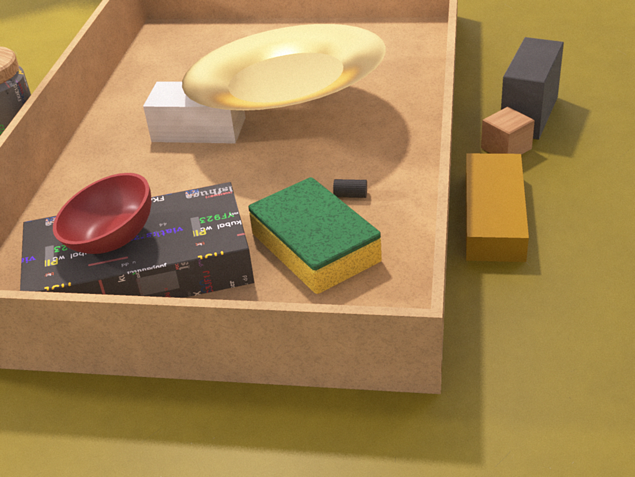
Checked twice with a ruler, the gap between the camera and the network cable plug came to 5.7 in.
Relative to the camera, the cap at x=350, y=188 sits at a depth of 31 in.
